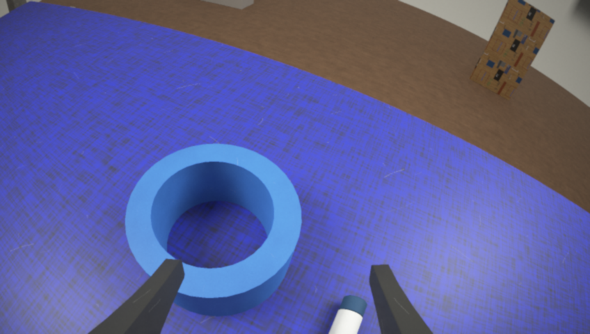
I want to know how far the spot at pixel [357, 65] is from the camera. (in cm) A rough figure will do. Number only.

215

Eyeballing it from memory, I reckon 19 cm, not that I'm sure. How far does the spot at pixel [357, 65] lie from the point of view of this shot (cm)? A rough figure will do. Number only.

215

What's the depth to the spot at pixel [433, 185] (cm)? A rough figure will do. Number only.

28

